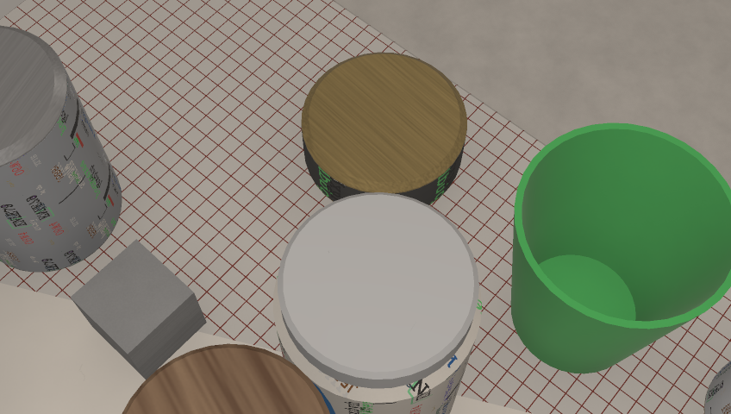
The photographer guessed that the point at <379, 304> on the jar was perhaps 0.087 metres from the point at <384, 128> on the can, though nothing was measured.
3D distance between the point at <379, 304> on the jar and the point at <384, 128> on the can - 0.161 metres
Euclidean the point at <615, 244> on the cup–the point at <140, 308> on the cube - 0.227 metres
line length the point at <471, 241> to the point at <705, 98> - 1.029 metres
